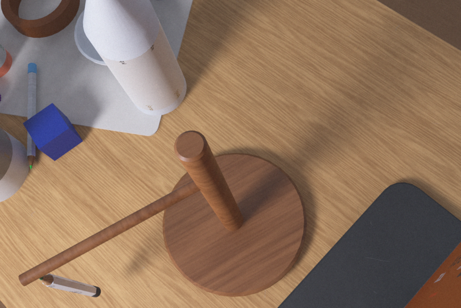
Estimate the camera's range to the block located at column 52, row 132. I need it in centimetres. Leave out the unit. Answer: 59.8
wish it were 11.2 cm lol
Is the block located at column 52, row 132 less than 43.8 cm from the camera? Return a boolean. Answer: False
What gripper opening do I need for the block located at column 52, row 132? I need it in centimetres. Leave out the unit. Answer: 4.7
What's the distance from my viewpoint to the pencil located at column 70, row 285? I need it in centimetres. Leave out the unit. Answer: 46.9
